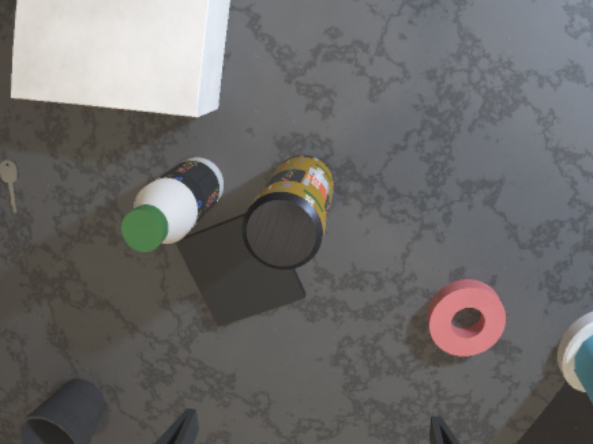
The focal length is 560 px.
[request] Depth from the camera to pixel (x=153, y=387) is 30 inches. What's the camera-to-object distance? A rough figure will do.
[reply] 30 inches, going by the figure you gave.
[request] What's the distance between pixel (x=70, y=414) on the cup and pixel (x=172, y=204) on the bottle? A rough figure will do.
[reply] It comes to 15 inches.
